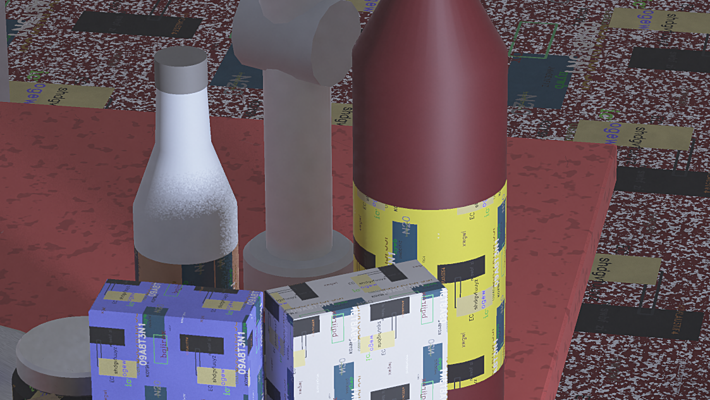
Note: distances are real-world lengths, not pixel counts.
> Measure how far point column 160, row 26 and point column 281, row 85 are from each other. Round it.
About 2 meters apart.
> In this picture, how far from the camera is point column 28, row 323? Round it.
Roughly 2.3 meters.
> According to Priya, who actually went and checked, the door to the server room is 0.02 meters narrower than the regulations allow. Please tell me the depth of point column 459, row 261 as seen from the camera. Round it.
The camera is 2.1 meters from point column 459, row 261.
